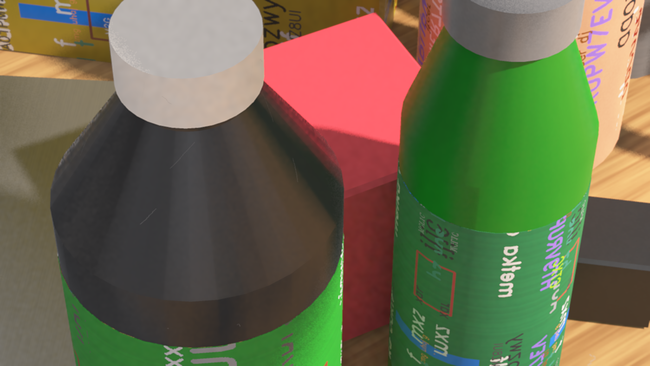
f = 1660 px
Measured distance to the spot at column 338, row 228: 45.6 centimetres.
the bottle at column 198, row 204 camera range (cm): 42.5
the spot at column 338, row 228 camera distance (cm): 45.6
